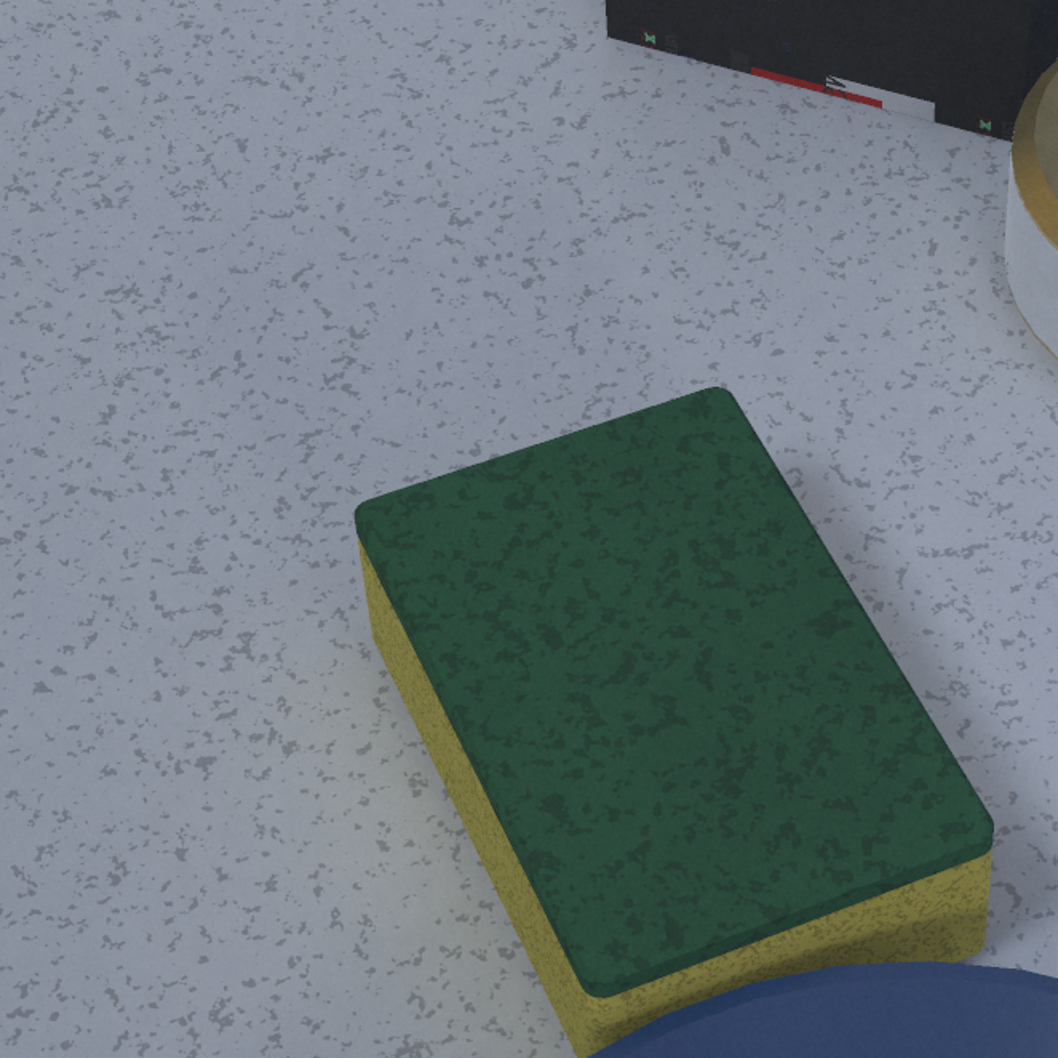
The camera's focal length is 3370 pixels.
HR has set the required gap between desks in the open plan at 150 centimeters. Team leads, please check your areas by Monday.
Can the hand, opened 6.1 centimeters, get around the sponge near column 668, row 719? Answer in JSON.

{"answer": false}

